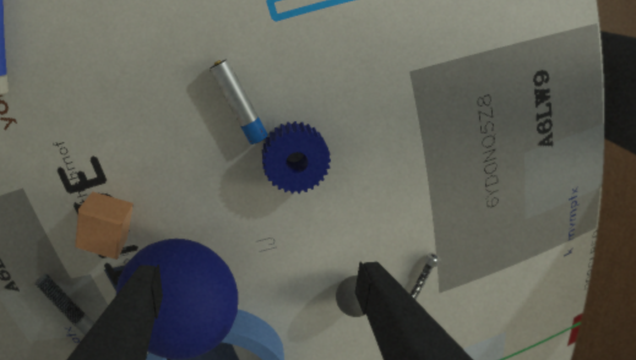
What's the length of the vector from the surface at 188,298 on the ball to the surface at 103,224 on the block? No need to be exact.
About 6 cm
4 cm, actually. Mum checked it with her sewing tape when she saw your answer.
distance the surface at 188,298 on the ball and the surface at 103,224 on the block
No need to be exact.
4 cm
